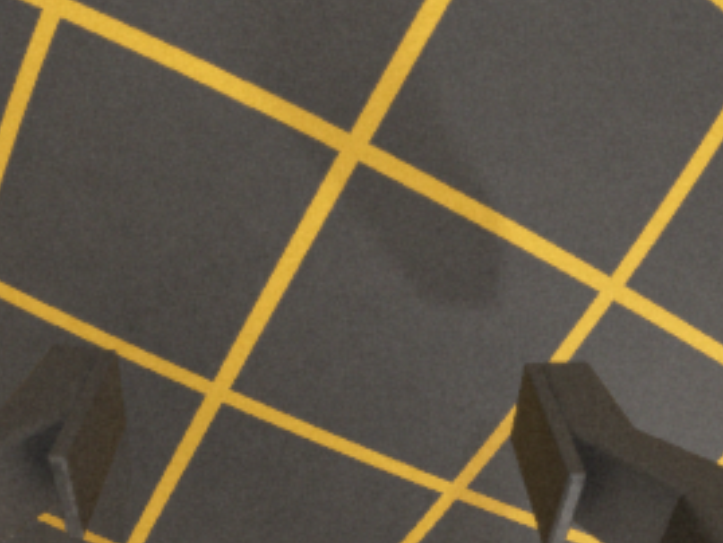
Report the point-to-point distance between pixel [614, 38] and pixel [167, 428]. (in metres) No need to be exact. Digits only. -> 0.1
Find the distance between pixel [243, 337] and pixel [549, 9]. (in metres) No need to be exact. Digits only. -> 0.07
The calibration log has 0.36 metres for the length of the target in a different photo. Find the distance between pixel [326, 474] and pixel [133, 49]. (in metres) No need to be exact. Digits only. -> 0.08
